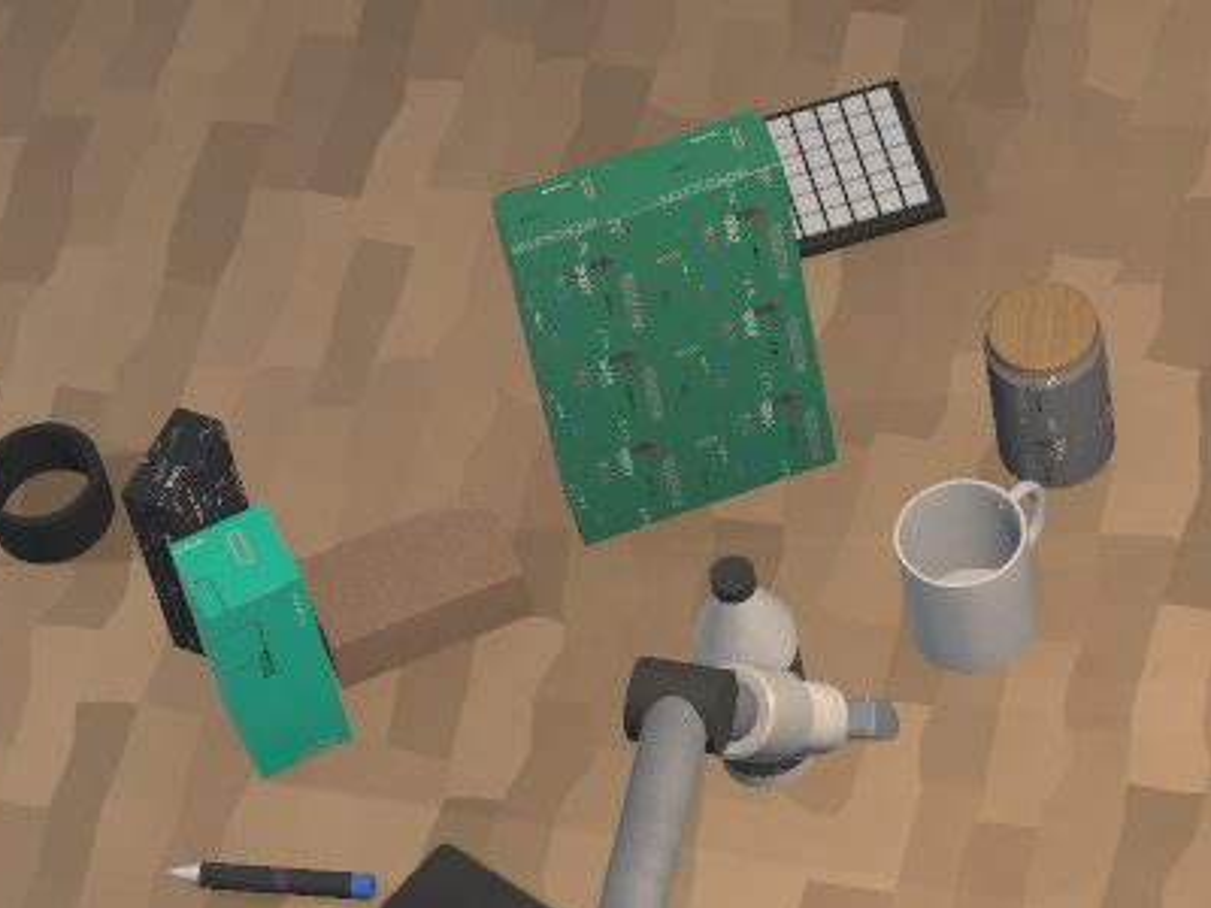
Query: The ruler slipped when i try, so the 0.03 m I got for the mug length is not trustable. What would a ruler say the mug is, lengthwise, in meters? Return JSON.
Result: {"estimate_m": 0.13}
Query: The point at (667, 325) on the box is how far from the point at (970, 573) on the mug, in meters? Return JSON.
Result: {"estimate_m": 0.29}
